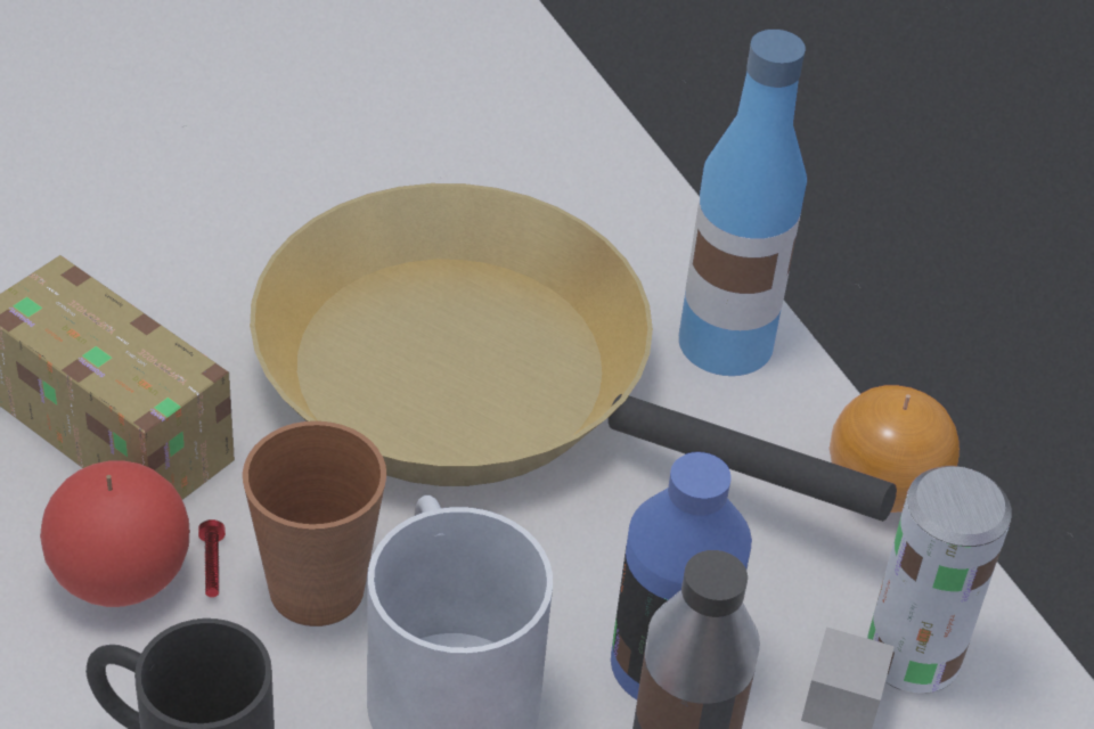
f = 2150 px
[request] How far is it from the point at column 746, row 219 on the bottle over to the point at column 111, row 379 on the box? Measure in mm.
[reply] 370 mm
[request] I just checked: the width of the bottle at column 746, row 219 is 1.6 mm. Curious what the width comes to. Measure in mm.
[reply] About 59 mm, going by the photo. Is 1.6 mm a typo?
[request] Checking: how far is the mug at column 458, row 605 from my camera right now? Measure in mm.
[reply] 1153 mm
